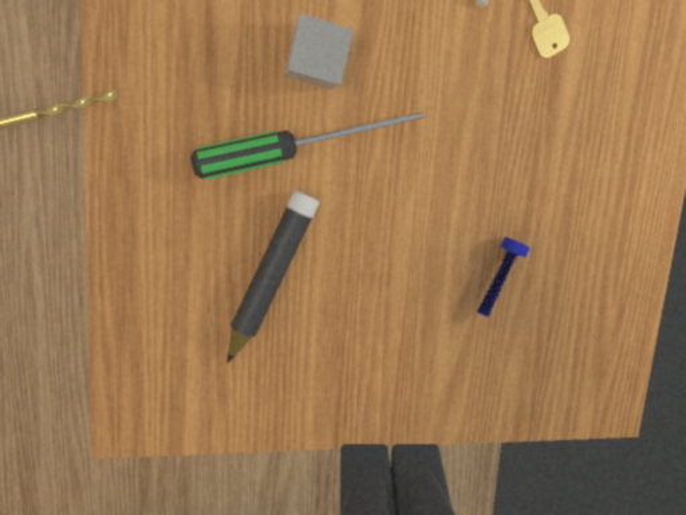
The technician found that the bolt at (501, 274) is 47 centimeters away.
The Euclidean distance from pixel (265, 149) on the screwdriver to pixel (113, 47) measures 13 centimeters.
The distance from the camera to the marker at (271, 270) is 42 centimeters.
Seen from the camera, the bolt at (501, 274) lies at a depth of 47 centimeters.
